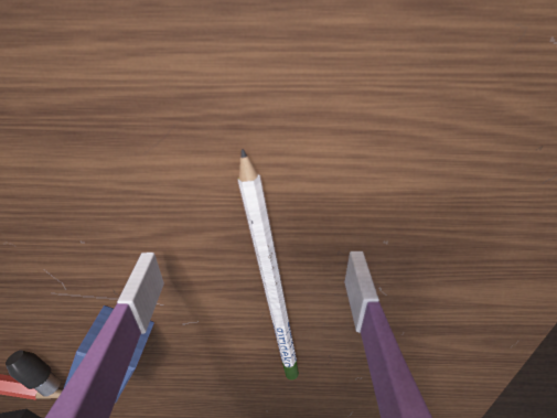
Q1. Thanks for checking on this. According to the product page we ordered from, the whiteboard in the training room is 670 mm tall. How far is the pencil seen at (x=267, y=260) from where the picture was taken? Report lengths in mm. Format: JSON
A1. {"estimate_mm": 132}

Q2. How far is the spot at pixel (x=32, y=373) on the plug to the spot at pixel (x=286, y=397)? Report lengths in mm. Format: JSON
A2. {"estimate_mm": 155}

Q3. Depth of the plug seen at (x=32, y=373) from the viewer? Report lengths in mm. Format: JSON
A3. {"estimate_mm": 181}

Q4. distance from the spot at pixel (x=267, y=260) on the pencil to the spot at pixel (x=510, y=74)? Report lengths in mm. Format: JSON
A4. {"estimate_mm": 105}

